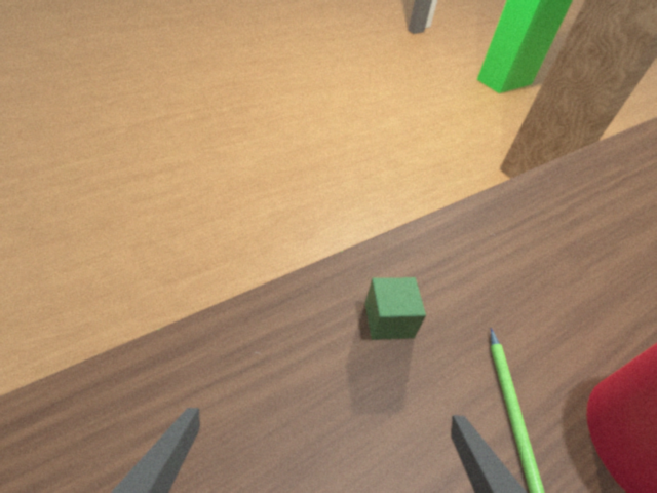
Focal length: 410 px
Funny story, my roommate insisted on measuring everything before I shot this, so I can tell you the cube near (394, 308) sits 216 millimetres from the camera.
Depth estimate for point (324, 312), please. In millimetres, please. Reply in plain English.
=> It's 240 millimetres away.
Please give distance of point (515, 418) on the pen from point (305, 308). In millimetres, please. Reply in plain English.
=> 122 millimetres
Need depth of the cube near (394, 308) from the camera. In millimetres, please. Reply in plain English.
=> I'll go with the given 216 millimetres.
